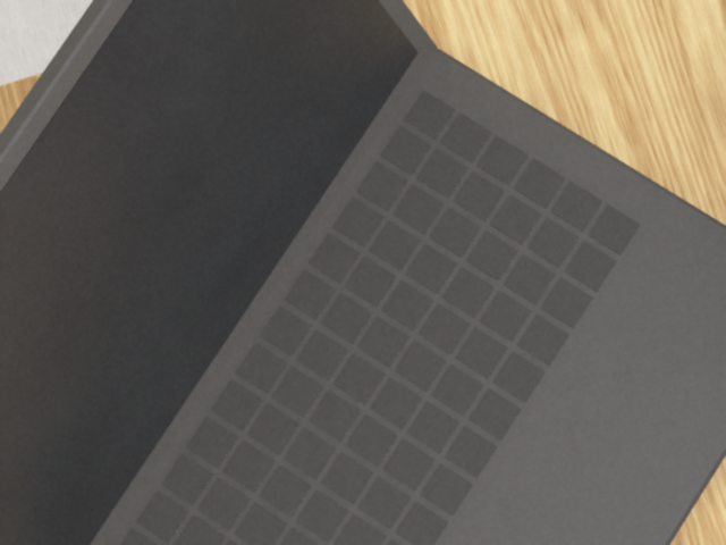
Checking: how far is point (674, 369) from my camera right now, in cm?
74.3
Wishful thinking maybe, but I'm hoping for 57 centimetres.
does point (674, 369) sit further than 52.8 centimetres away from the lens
yes
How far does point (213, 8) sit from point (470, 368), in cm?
19.9
